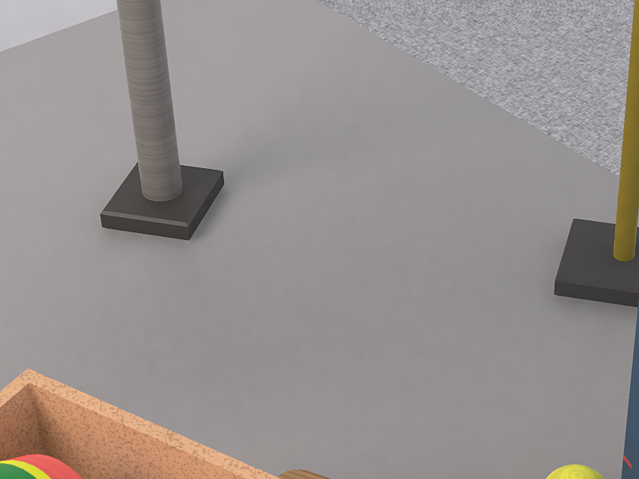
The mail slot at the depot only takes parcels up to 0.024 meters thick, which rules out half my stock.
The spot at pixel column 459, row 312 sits 0.996 meters from the camera.
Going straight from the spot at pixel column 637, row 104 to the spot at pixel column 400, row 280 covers 0.197 meters.
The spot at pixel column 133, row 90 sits 1.038 meters from the camera.
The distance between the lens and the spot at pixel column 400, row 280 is 1.027 meters.
